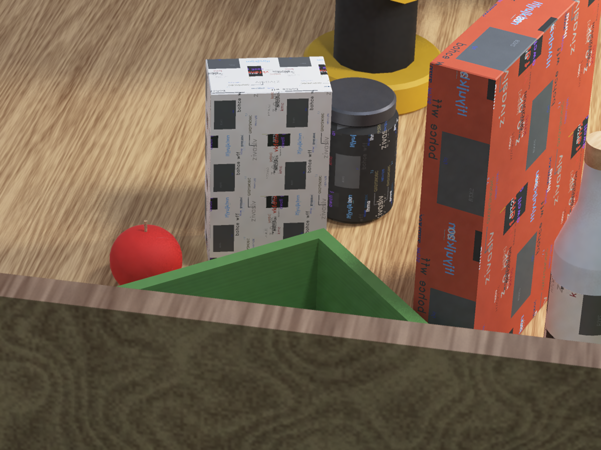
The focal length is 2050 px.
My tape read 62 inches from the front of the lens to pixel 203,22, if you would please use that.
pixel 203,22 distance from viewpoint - 62 inches
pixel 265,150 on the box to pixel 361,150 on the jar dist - 3 inches
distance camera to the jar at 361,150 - 51 inches
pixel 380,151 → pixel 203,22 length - 13 inches
